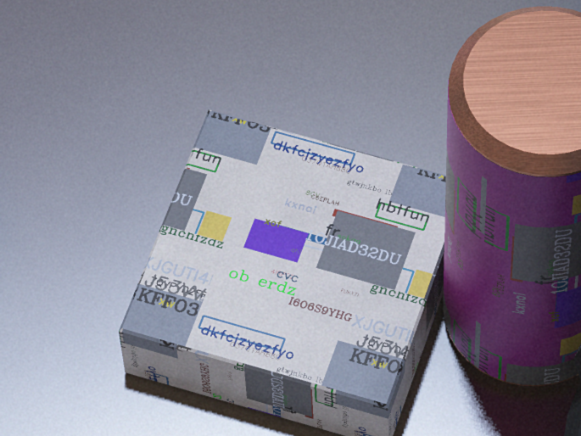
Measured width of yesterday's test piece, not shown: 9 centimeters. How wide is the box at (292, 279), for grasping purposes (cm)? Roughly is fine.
8 centimeters
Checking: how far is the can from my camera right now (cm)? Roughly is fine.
93 centimeters
